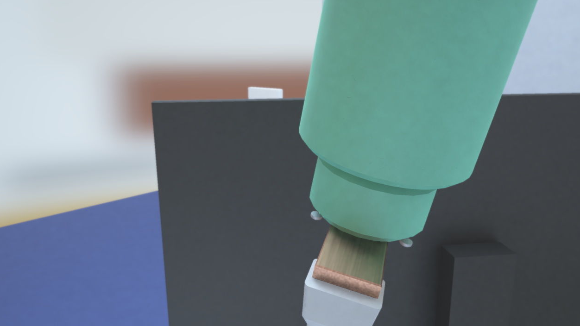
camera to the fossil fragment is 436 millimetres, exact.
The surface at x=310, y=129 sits 168 millimetres from the camera.
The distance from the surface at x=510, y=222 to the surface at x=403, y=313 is 126 millimetres.
